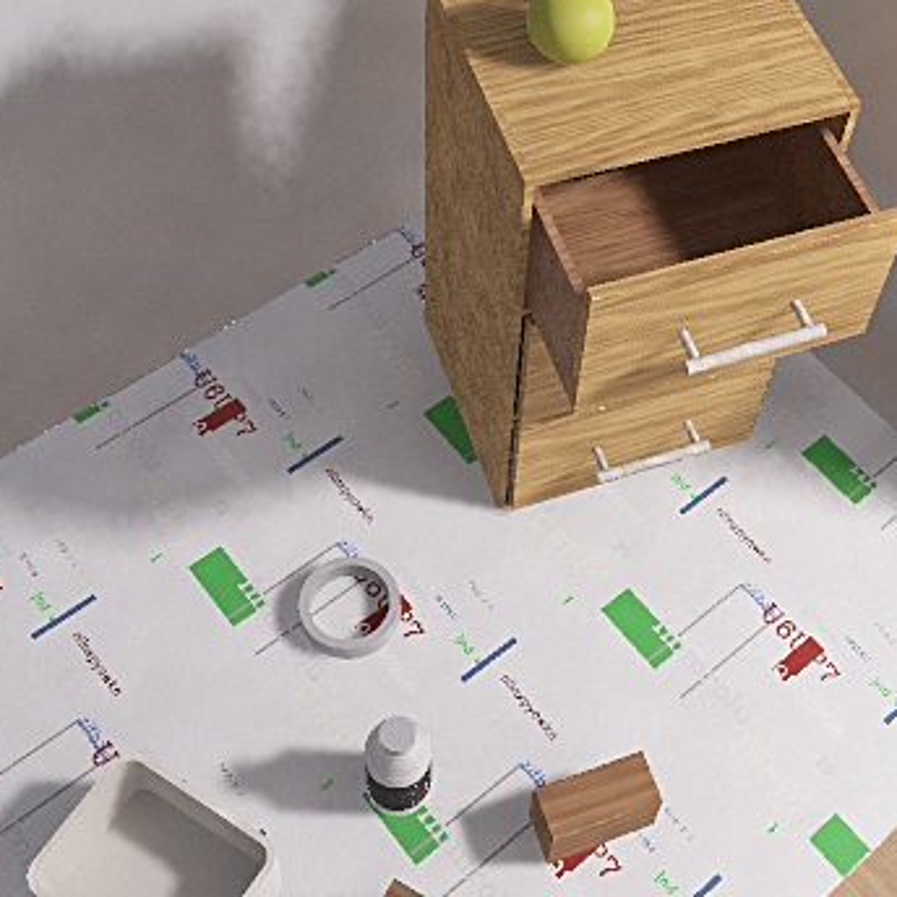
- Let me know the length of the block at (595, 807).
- Approx. 0.11 metres
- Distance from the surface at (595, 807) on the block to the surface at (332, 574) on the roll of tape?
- Approx. 0.34 metres
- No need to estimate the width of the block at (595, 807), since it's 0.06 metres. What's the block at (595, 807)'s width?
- 0.06 metres
